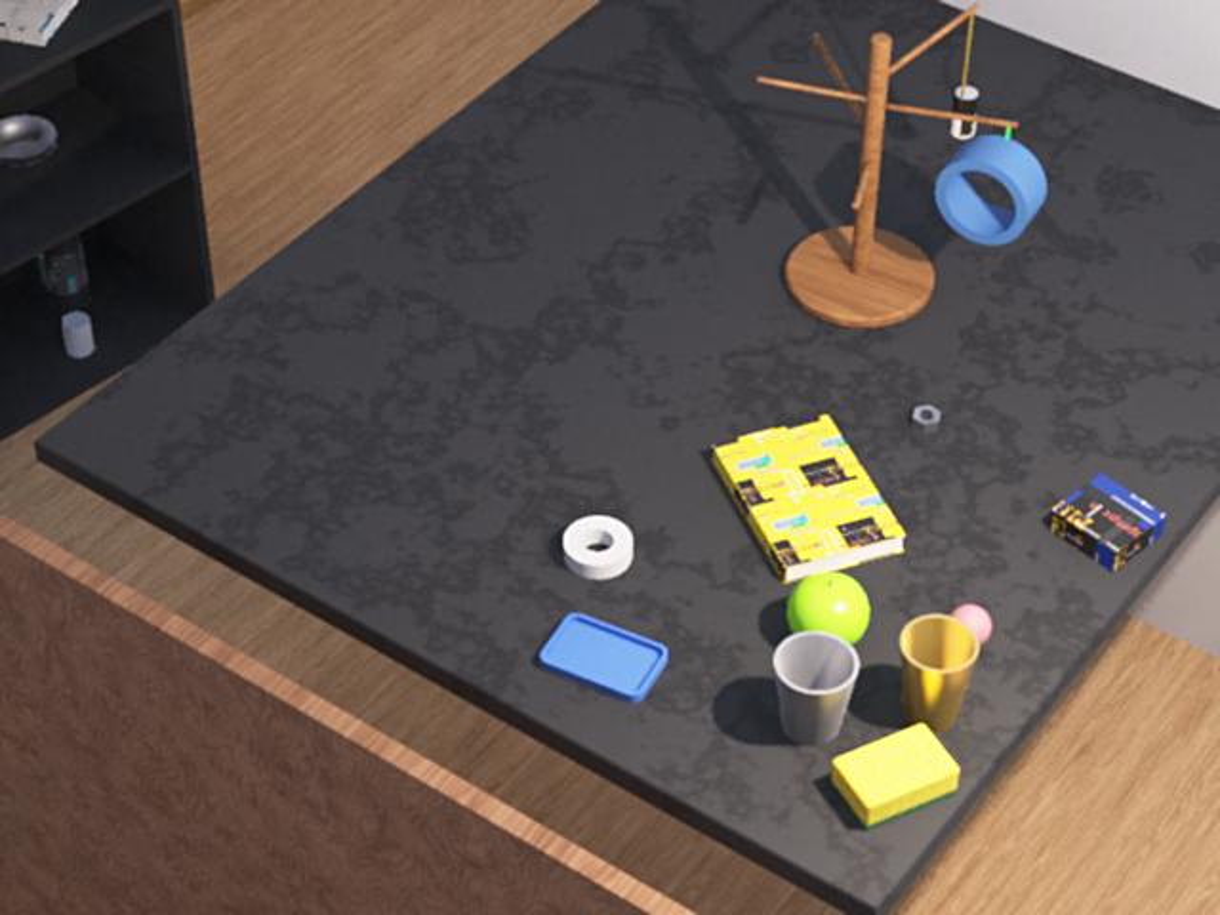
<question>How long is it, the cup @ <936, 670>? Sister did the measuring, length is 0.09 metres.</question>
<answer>0.09 metres.</answer>
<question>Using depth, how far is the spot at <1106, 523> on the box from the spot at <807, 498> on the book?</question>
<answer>0.25 metres.</answer>
